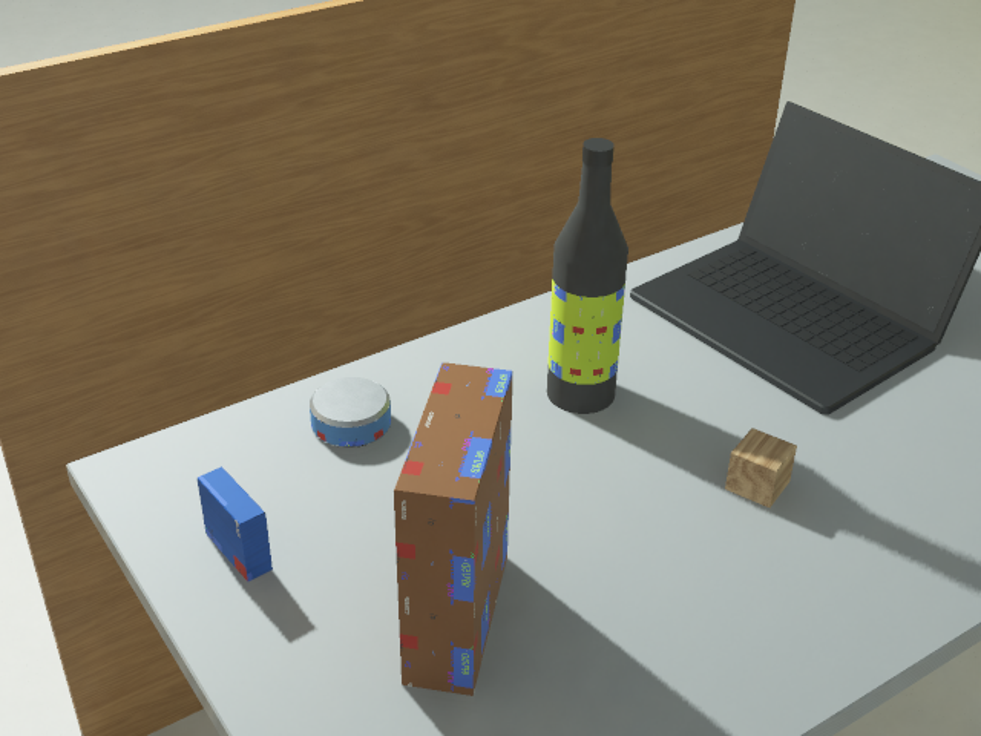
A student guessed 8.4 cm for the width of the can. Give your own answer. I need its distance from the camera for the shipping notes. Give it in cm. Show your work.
True span ≈ 8.2 cm
Edges: (310, 412), (390, 412)
Span in the image = 390 - 310 = 80 px
Focal length ≈ 1250 px
Depth = focal length · true span / span in the image = 1250 · 8.2 / 80 = 128.1 cm
